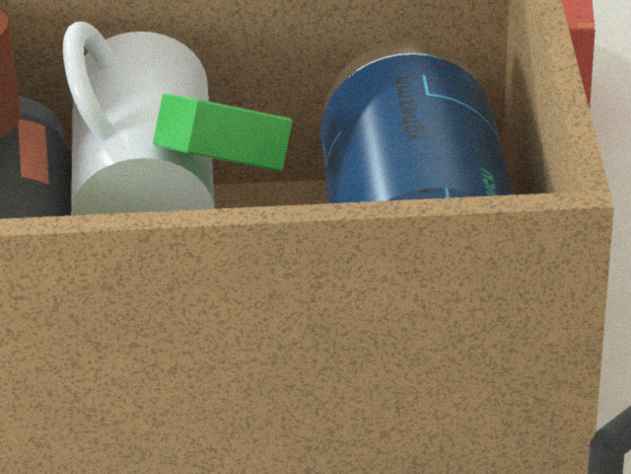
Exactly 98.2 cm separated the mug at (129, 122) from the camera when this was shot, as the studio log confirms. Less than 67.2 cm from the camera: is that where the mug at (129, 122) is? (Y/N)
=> N
